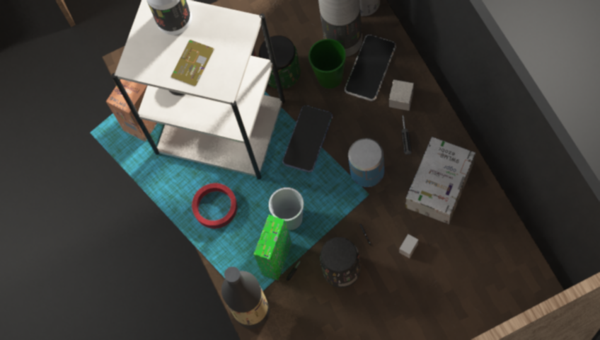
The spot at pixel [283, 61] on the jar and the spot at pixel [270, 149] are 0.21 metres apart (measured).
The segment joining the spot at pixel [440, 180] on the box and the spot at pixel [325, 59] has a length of 0.41 metres.
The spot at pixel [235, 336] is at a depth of 3.21 metres.
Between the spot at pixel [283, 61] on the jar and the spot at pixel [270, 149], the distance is 0.21 metres.
